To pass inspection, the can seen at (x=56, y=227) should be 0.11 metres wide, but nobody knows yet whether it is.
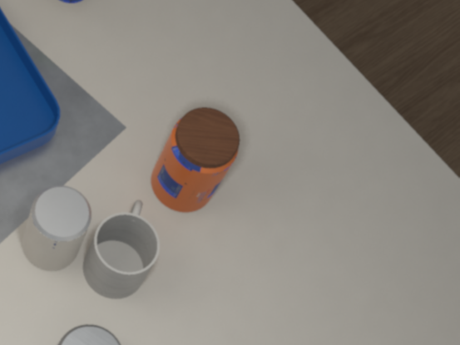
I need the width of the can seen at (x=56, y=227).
0.07 metres
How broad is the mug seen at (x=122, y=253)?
0.09 metres
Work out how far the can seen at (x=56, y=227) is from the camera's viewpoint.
1.37 metres
